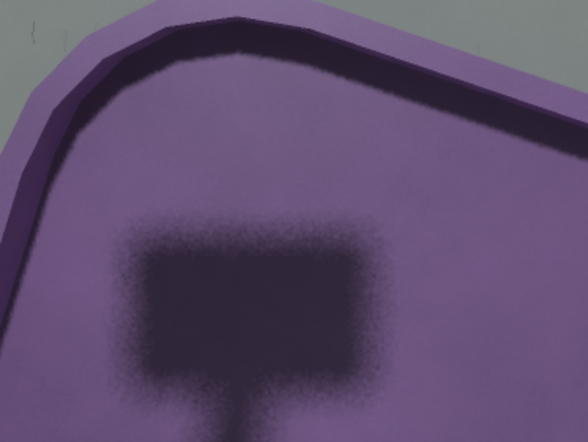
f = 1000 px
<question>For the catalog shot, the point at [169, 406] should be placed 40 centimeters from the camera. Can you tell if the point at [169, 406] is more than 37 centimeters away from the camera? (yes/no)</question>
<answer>no</answer>
